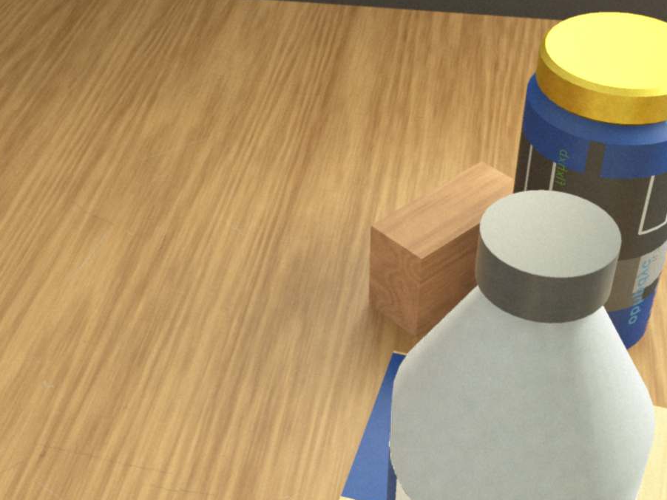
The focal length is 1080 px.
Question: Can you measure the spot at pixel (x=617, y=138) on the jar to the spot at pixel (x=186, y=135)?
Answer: I'd say 27.3 cm.

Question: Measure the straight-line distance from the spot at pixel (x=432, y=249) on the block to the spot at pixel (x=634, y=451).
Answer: 19.7 cm

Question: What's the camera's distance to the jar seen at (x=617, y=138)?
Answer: About 38 cm.

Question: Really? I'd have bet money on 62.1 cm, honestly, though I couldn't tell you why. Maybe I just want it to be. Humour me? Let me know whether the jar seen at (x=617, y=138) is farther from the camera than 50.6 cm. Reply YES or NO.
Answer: NO

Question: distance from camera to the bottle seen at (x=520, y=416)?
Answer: I'd say 24.1 cm.

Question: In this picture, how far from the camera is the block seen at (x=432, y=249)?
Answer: It's about 44.1 cm away.

